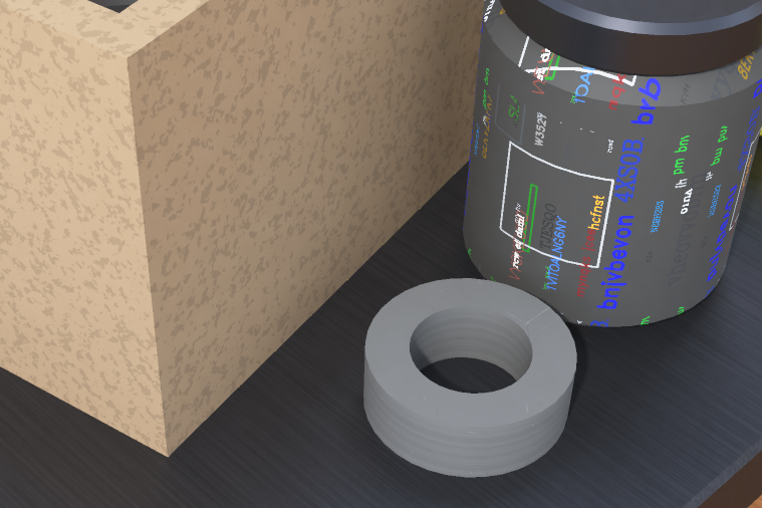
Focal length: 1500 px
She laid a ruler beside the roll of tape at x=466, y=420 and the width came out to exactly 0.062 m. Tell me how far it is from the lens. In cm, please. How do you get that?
True size = 6.2 cm (your figure)
Edges: (364, 369), (572, 385)
Apparent size = sqrt((572 - 364)**2 + (385 - 369)**2) = 209 px
Depth = focal length * true size / apparent size = 1500 * 6.2 / 209 = 44.5 cm
